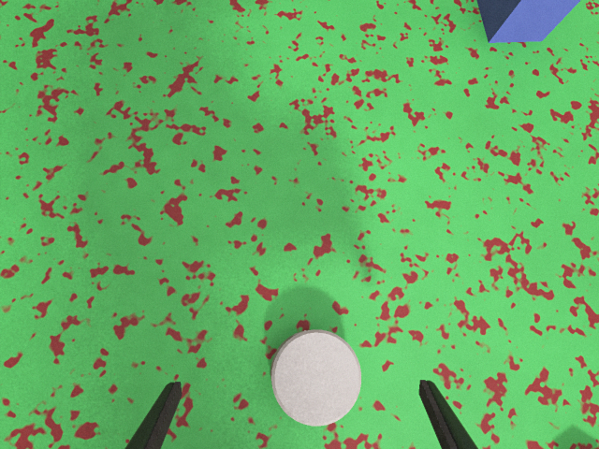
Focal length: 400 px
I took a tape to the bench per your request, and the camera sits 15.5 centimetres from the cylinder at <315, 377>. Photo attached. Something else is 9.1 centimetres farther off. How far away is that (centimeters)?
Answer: 24.6 centimetres
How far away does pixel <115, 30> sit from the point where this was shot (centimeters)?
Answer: approx. 21.4 centimetres
